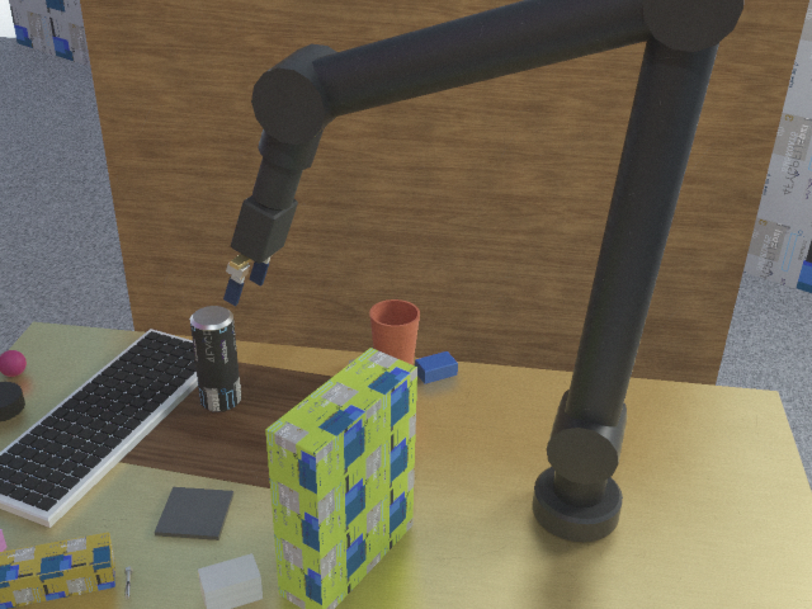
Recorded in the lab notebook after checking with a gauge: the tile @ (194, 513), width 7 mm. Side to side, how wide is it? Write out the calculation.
7 mm can't be right, so I'll go by the picture.
Distance from the camera ≈ 103.5 cm
Endpoints: (164, 511), (226, 515)
Size in pixels = √((226 − 164)² + (515 − 511)²) = 62 px
Focal length ≈ 930 px
Actual size = distance from the camera × size in pixels / focal length = 103.5 × 62 / 930 = 6.9 cm
